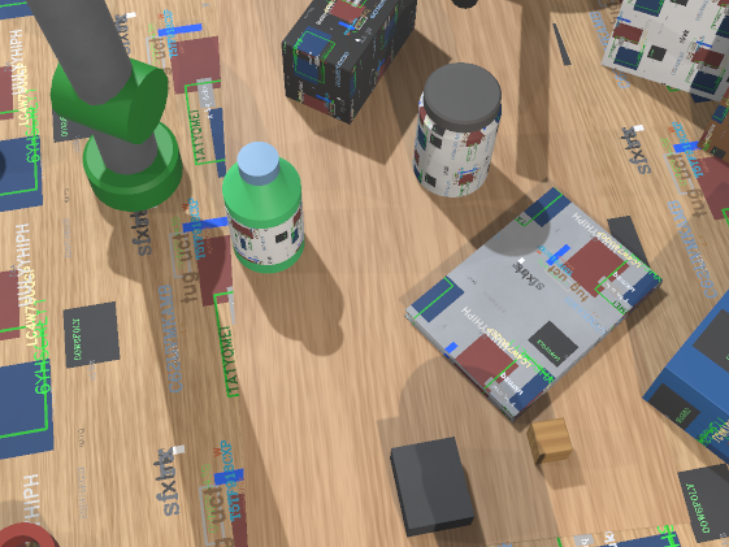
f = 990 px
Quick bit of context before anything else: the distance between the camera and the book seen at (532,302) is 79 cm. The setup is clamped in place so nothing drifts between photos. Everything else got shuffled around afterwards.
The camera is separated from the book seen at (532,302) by 79 cm.
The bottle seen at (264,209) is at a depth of 73 cm.
